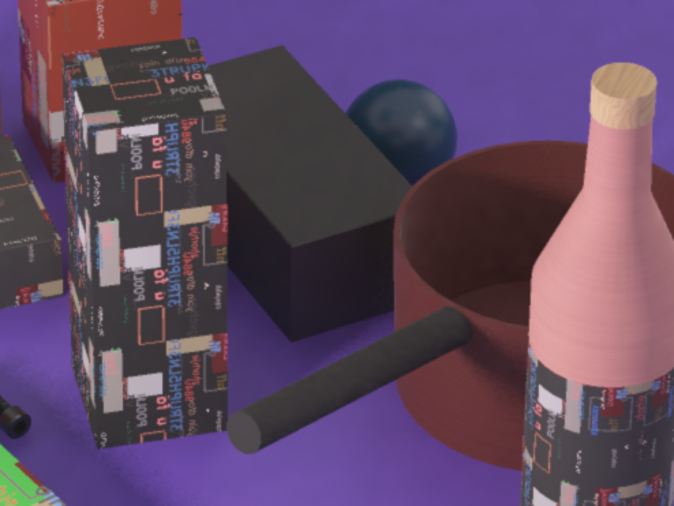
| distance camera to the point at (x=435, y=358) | 2.08 m |
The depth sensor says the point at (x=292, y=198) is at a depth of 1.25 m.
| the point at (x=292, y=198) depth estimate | 1.25 m |
